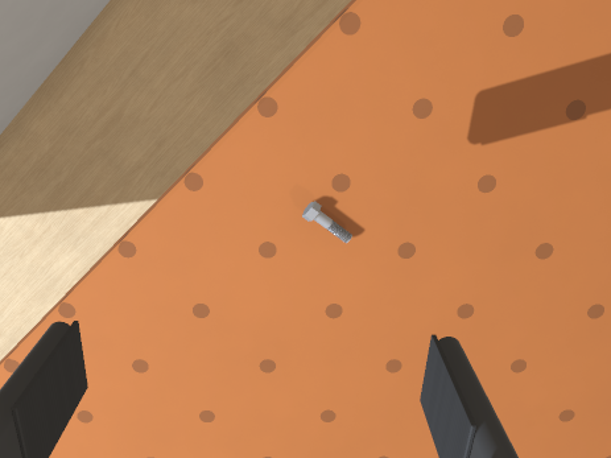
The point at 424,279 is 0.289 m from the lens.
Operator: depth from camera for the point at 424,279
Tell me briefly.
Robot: Seen from the camera, the point at 424,279 lies at a depth of 0.289 m.
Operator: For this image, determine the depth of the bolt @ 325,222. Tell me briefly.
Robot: The camera is separated from the bolt @ 325,222 by 0.265 m.
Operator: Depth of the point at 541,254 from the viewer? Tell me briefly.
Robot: The camera sees the point at 541,254 at a depth of 0.287 m.
